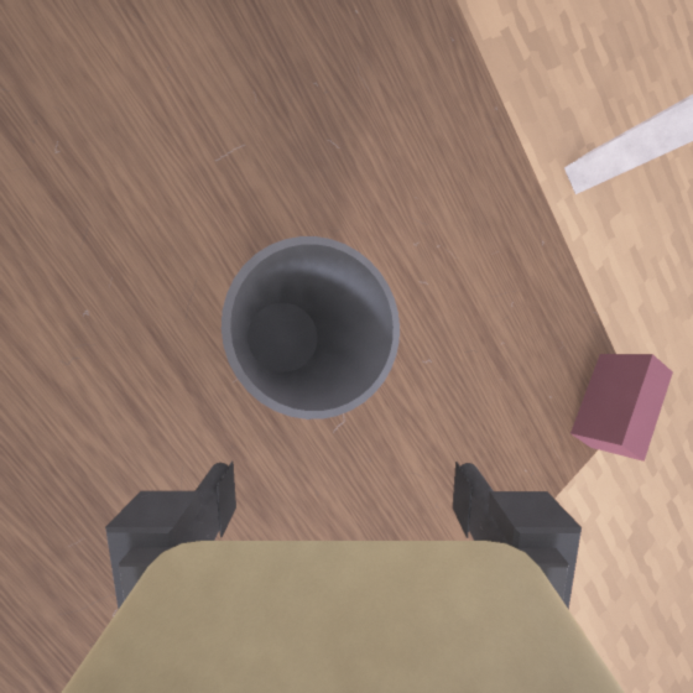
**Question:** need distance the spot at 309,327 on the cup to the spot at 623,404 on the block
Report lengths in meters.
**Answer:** 0.25

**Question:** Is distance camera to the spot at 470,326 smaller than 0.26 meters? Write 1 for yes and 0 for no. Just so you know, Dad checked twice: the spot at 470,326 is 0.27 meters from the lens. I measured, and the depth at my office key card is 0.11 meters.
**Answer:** 0

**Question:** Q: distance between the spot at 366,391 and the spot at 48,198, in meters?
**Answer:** 0.2

